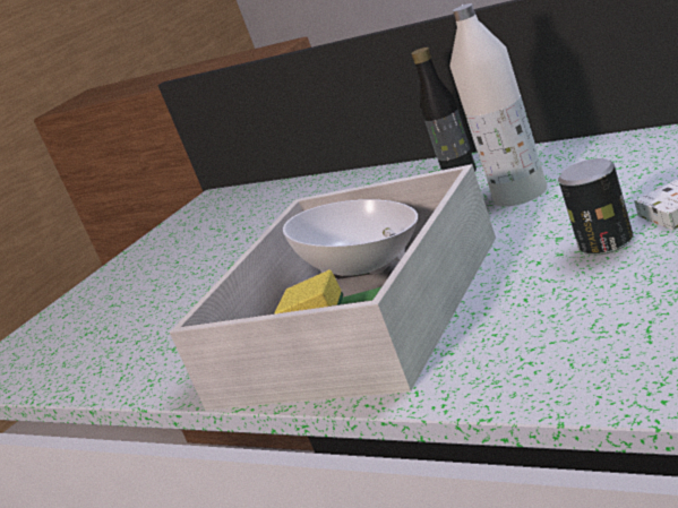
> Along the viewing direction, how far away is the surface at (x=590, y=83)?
1782 mm
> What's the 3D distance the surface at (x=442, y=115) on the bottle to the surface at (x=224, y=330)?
678 mm
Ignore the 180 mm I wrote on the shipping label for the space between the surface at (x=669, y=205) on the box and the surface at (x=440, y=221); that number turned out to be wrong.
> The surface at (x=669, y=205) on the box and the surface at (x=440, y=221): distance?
302 mm
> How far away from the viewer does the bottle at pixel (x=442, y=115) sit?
1820 mm
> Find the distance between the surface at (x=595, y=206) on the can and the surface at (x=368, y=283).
370 mm
